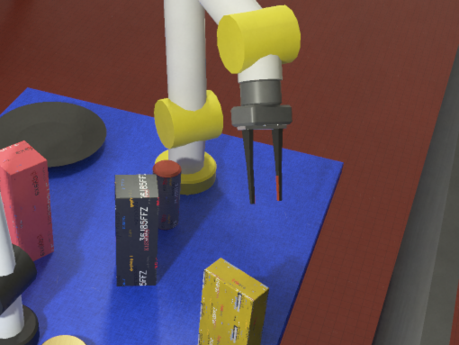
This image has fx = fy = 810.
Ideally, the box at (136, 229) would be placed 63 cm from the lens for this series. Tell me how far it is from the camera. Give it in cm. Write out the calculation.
Real size ≈ 7.1 cm
Opposite edges: (115, 230), (157, 229)
Size in the image = sqrt((157 - 115)^2 + (230 - 229)^2) = 42 px
Depth = focal length * real size / size in the image = 810 * 7.1 / 42 = 136.9 cm
